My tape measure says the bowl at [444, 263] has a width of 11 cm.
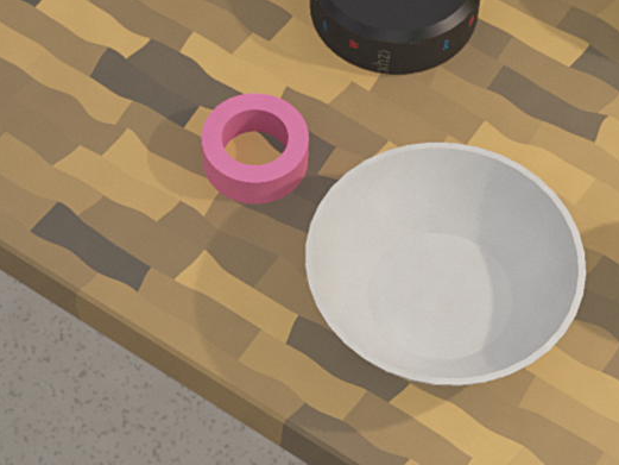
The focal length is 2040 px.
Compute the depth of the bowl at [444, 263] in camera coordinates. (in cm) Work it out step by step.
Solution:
Physical size: about 11.0 cm (your figure)
Opposite edges: (305, 264), (583, 264)
Size in the image = 583 - 305 = 278 px
Distance from the camera = focal length * physical size / size in the image = 2040 * 11.0 / 278 = 80.7 cm
